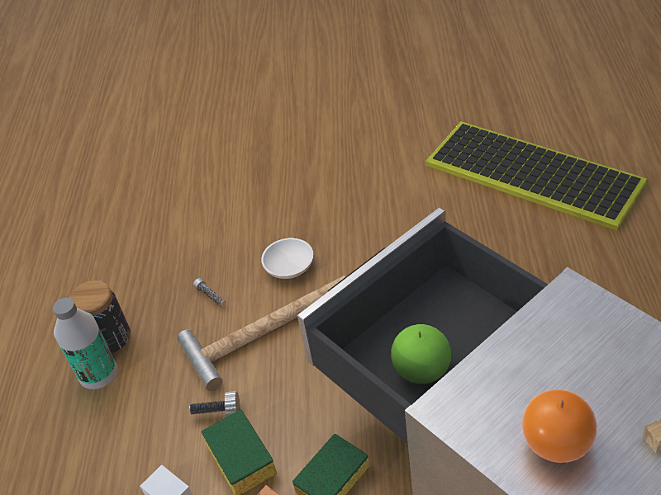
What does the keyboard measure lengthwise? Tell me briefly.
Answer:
around 356 mm
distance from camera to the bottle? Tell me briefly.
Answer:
Approximately 1219 mm.
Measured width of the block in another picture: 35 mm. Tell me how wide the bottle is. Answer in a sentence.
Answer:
I'd estimate 58 mm.
